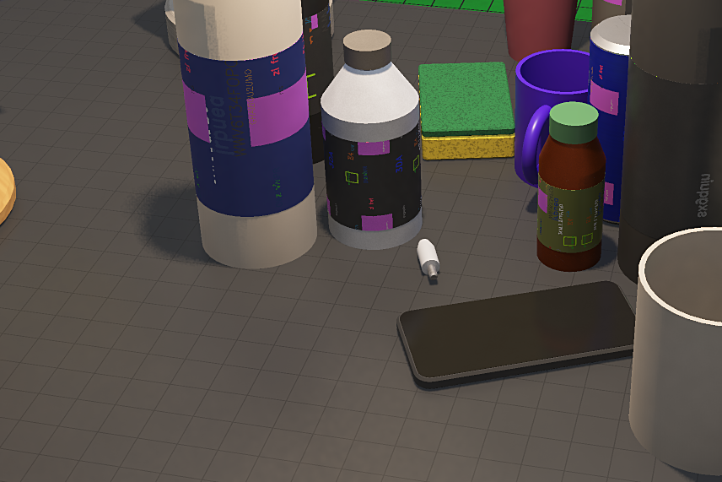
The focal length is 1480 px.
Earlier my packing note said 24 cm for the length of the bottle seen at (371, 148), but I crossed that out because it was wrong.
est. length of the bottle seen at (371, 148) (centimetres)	14.4
